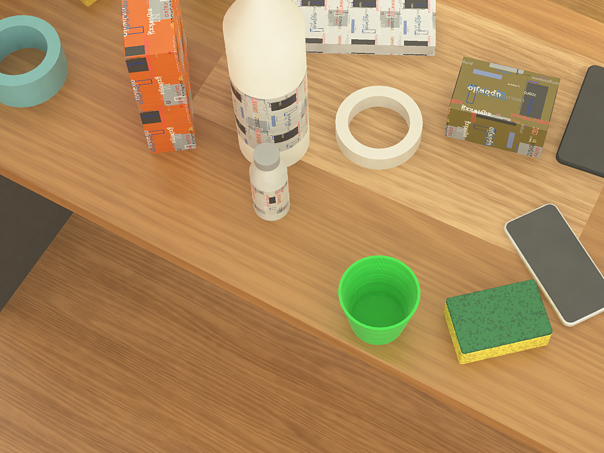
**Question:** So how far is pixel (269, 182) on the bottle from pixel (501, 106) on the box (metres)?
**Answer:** 0.3

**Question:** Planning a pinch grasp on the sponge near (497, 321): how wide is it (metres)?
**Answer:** 0.07

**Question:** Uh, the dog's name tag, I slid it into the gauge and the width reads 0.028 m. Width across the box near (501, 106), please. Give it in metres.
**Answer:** 0.12

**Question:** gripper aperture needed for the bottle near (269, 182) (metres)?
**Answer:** 0.04

